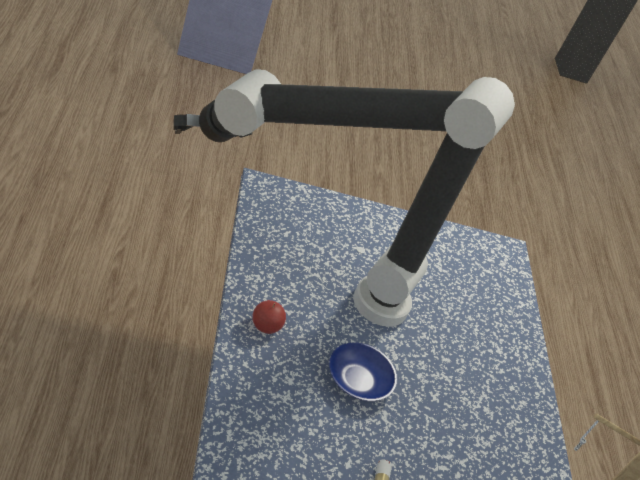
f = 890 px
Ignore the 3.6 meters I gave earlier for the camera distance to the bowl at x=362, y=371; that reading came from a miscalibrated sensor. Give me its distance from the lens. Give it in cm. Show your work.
Real size ≈ 13.4 cm
Edges: (338, 347), (386, 395)
Apparent size = sqrt((386 - 338)^2 + (395 - 347)^2) = 68 px
Depth = focal length * real size / apparent size = 890 * 13.4 / 68 = 175.4 cm
